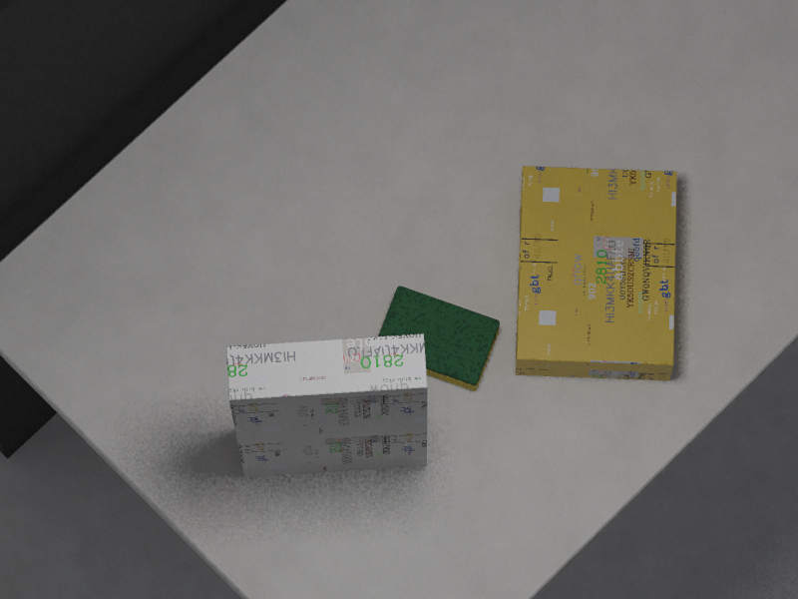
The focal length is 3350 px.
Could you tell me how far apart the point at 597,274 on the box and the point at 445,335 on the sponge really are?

Close to 0.17 metres.

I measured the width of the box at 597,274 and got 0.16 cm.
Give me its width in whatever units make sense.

Roughly 0.16 metres. The 0.16 cm figure must have the wrong number or unit.

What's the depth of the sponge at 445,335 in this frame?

3.49 metres.

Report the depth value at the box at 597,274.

Roughly 3.48 metres.

